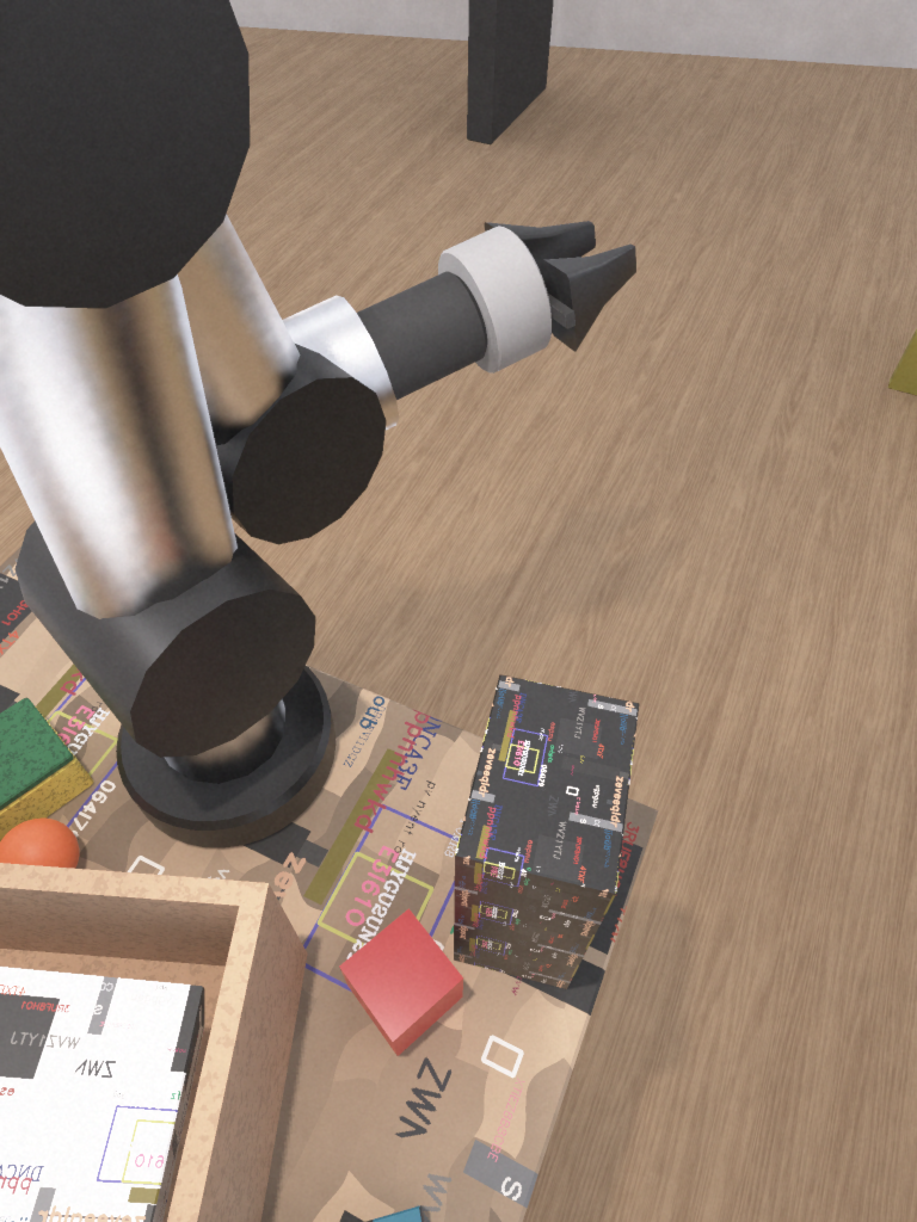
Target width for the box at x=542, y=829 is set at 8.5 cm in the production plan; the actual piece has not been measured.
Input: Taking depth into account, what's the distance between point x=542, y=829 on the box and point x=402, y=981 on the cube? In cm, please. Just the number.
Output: 13.8
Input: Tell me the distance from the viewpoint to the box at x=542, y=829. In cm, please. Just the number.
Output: 32.3
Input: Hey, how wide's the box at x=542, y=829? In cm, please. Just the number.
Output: 6.3
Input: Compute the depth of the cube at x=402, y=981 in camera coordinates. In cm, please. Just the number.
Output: 40.1
